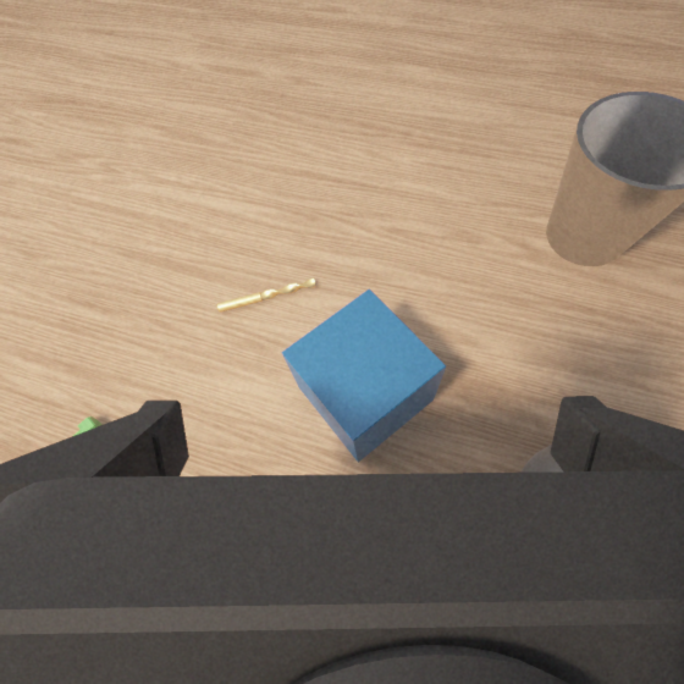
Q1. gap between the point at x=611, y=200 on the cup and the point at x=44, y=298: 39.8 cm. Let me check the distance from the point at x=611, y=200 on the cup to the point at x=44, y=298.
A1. 39.8 cm.

